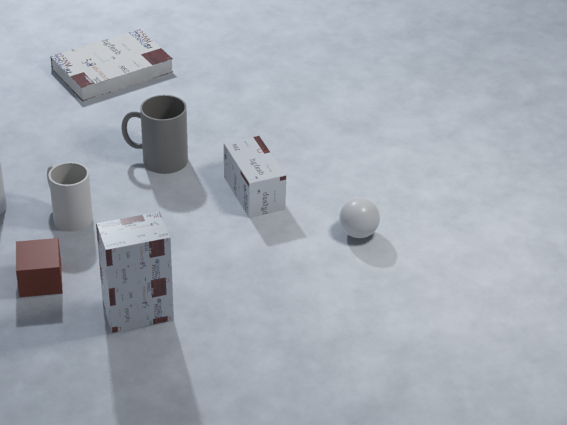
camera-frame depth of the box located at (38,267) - 1.9 meters
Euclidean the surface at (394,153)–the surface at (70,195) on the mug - 0.6 meters
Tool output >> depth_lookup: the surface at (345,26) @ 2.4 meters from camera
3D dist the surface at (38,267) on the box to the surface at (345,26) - 0.9 meters
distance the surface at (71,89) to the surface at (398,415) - 0.9 meters
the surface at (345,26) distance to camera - 2.4 meters
